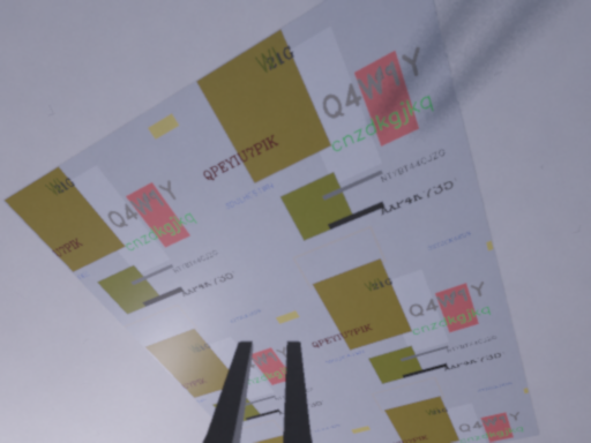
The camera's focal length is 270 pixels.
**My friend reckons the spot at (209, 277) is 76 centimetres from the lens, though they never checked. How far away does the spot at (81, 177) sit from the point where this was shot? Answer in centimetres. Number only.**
13

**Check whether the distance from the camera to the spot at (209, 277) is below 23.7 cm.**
yes

